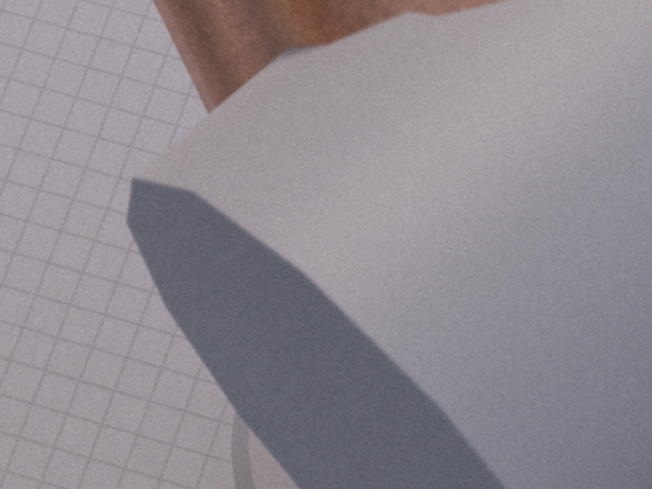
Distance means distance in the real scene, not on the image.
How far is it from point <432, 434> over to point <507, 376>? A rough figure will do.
1 cm.
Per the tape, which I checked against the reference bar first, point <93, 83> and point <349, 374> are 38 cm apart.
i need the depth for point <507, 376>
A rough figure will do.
18 cm.
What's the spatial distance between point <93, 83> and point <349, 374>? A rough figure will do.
38 cm.
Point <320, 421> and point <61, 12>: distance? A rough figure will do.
37 cm.
